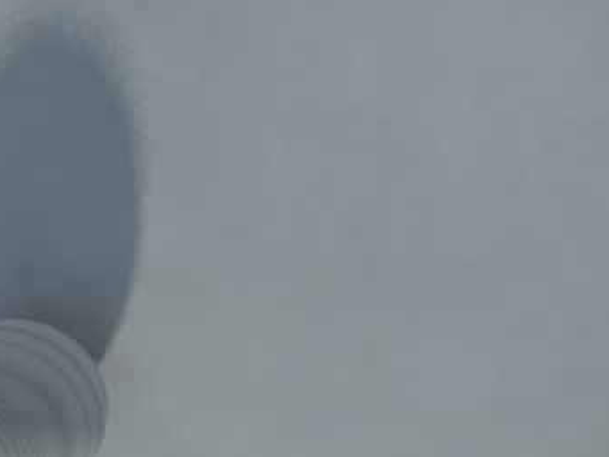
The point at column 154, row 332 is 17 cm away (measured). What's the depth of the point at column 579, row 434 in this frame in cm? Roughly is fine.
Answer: The camera is 18 cm from the point at column 579, row 434.
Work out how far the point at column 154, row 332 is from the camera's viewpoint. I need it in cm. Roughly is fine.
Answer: I'll go with the given 17 cm.
